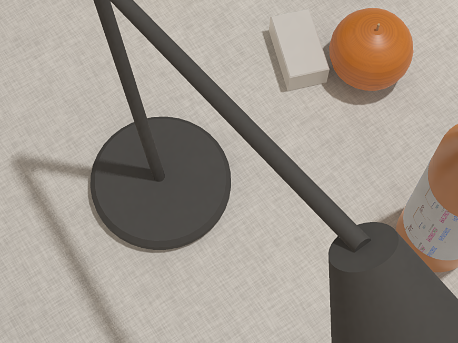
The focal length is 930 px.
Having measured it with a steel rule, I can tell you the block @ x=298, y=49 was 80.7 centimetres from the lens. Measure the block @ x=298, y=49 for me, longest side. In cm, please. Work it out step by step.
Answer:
Distance from the camera: about 80.7 cm (given)
Endpoints: (287, 13), (310, 85)
Size in pixels = sqrt((310 - 287)^2 + (85 - 13)^2) = 76 px
Actual size = distance from the camera * size in pixels / focal length = 80.7 * 76 / 930 = 6.6 cm
